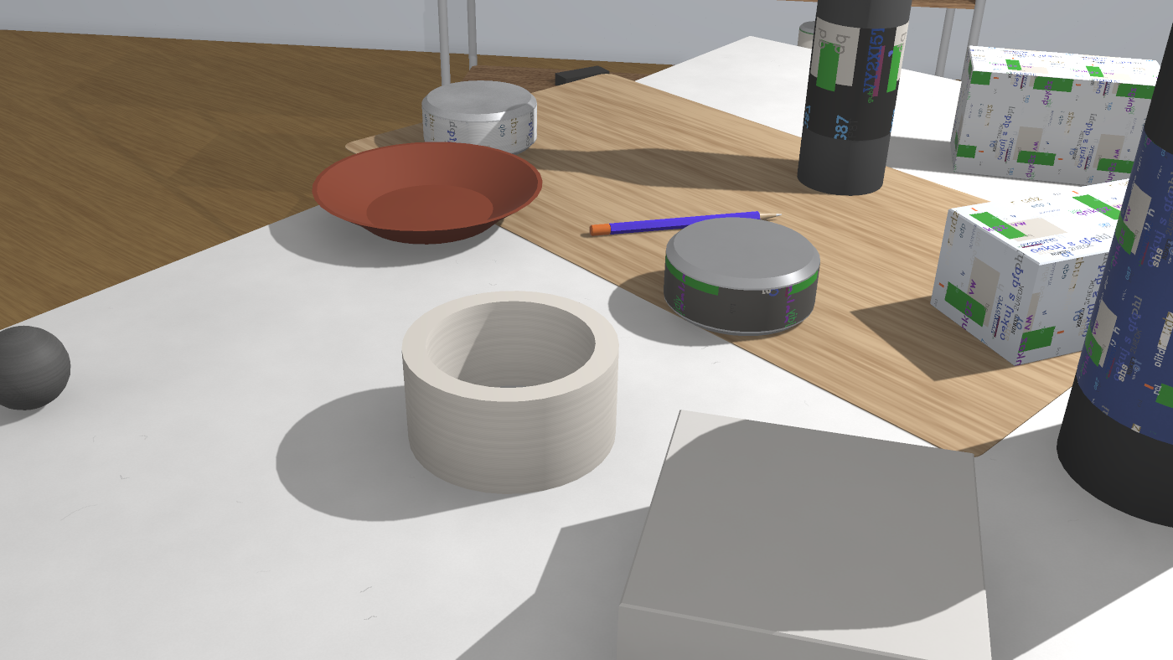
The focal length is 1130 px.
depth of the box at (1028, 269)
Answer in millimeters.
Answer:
565 millimeters.
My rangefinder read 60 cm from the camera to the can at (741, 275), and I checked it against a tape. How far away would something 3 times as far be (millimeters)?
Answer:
1800 millimeters.
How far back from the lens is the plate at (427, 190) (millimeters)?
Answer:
770 millimeters.
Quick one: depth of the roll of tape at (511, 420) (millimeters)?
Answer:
475 millimeters.
